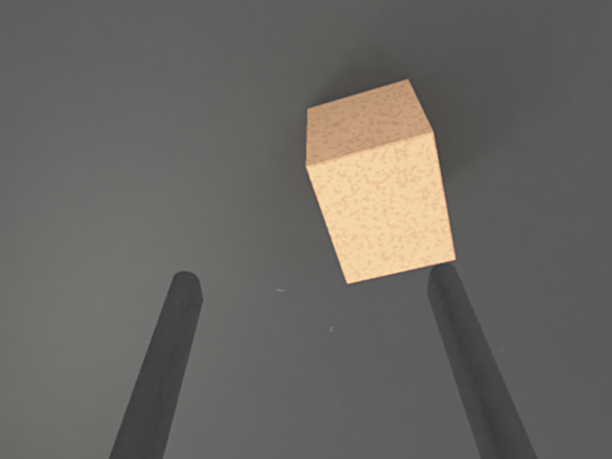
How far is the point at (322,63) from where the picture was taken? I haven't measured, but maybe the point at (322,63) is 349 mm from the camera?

approximately 239 mm

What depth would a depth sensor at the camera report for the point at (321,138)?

approximately 217 mm

